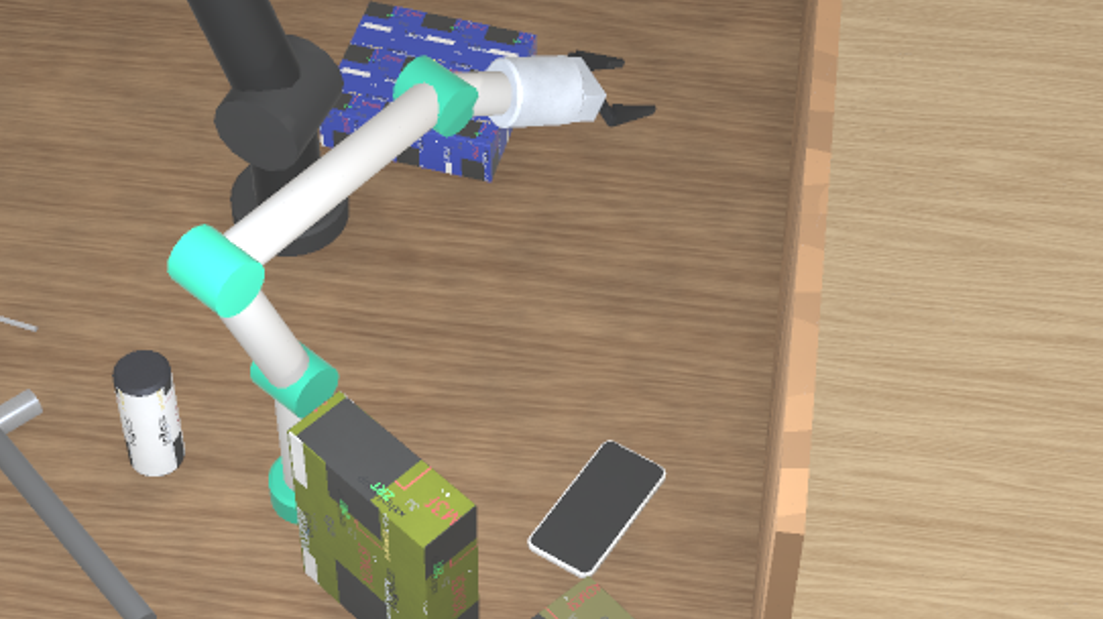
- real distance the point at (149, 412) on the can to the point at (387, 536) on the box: 0.31 metres.
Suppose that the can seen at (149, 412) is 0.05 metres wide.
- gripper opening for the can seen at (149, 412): 0.05 metres.
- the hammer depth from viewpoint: 2.18 metres.
